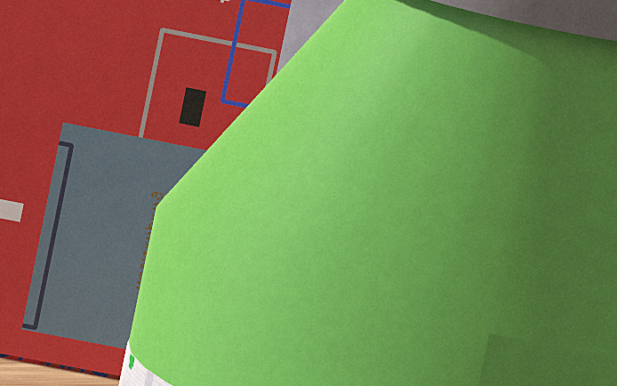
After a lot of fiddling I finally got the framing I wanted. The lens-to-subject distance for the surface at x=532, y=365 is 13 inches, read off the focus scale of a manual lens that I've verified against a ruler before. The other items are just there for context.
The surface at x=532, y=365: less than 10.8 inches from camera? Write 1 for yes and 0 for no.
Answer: 0
